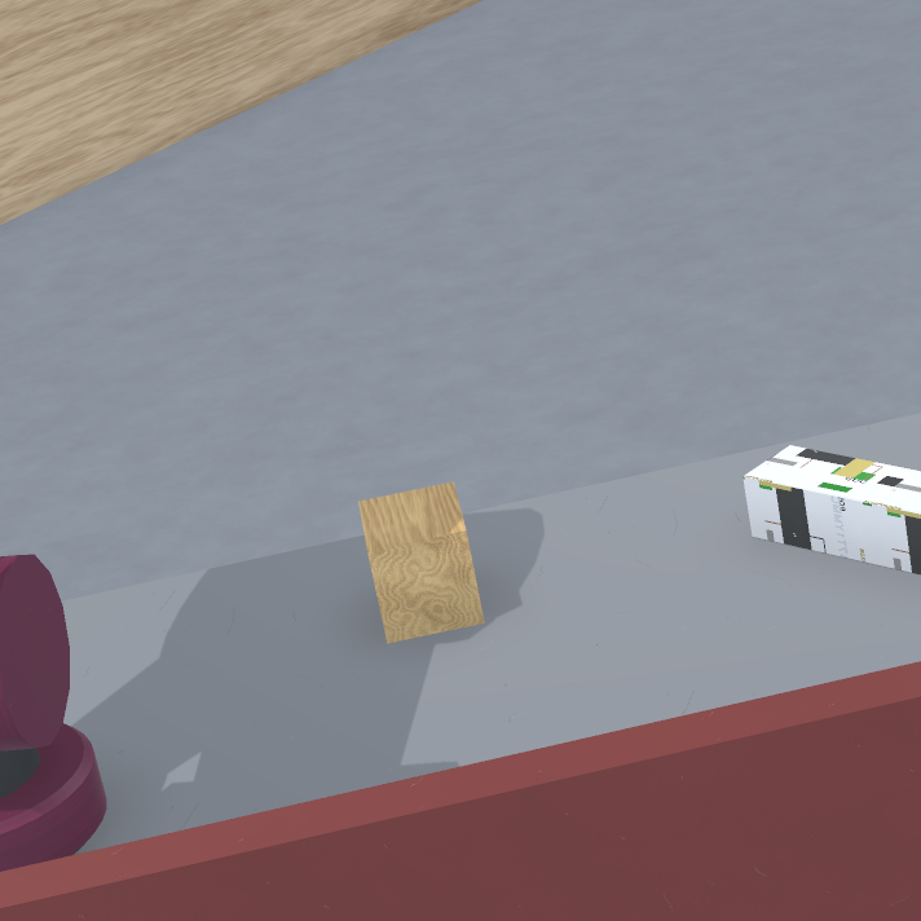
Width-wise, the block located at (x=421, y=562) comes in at 0.05 m.
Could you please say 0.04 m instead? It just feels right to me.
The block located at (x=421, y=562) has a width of 0.05 m.
